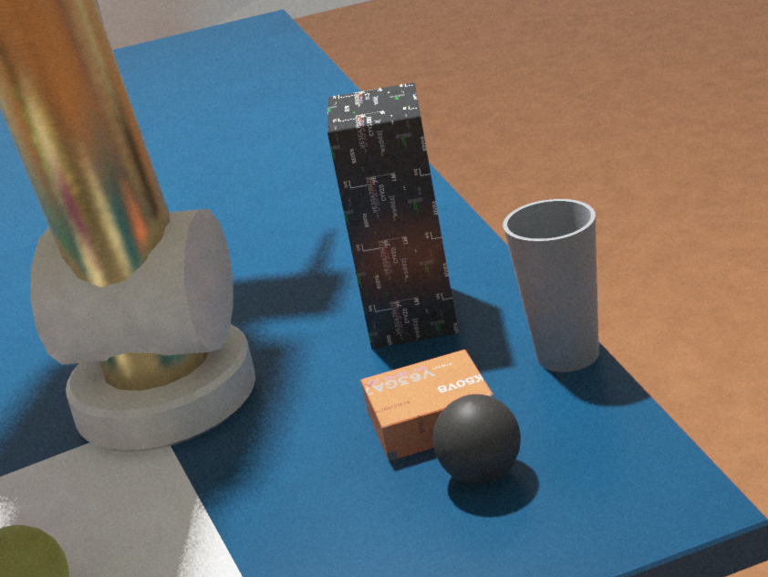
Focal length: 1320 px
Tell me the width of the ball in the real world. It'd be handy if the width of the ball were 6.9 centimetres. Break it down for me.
Distance from the camera ~ 83.5 cm
Endpoints: (445, 469), (507, 407)
Size in pixels = sqrt((507 - 445)**2 + (469 - 407)**2) = 88 px
Actual size = distance from the camera * size in pixels / focal length = 83.5 * 88 / 1320 = 5.6 cm
